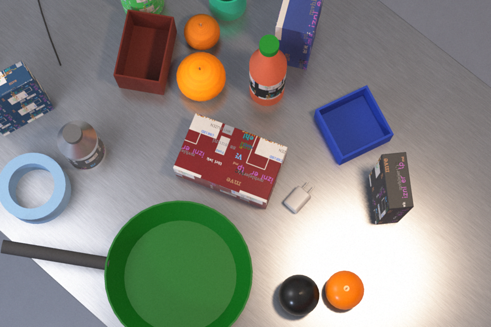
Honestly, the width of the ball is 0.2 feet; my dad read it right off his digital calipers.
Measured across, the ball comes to 0.2 feet.
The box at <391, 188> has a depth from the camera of 4.3 feet.
